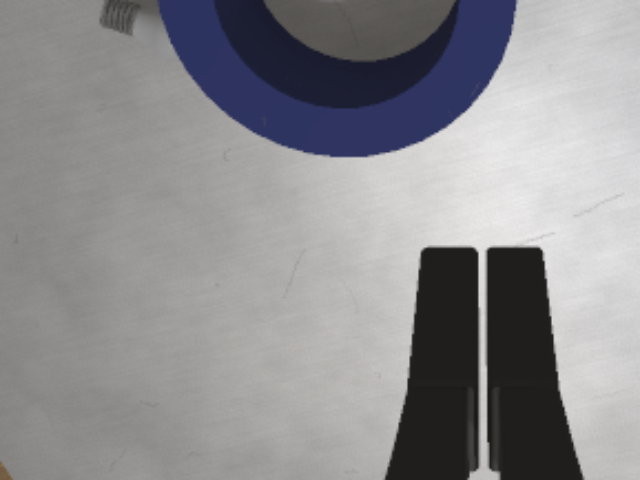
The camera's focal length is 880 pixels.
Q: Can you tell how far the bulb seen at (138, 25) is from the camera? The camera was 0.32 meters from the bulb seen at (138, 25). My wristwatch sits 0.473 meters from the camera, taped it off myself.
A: 0.32 meters
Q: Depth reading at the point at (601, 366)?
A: approximately 0.381 meters
